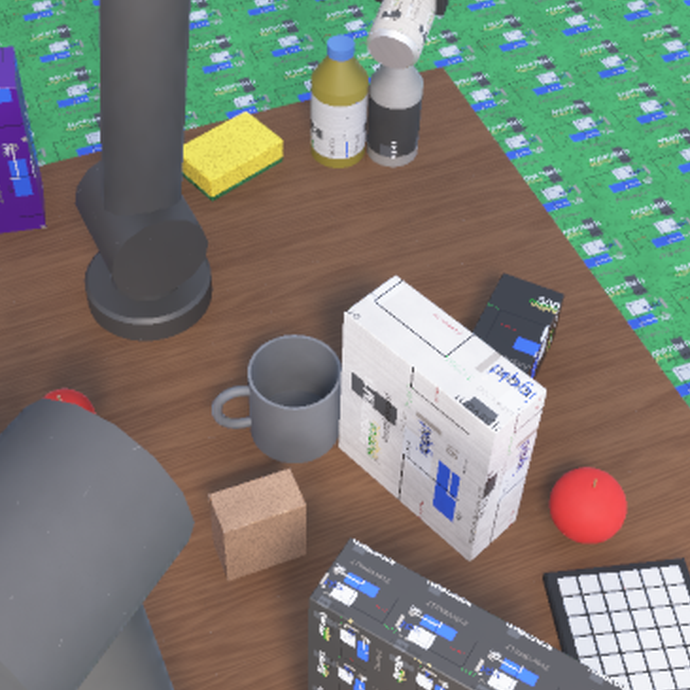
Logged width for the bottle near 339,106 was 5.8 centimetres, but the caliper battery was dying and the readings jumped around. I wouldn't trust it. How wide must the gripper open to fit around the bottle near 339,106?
6.2 centimetres
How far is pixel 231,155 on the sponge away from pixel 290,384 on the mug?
32.3 centimetres
